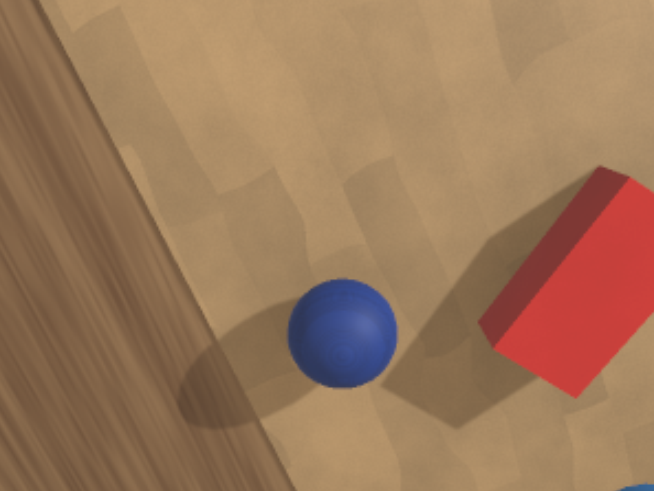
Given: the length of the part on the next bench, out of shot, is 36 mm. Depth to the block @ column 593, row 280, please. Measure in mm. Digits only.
225
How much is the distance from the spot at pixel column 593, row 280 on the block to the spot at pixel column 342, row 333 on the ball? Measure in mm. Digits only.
85
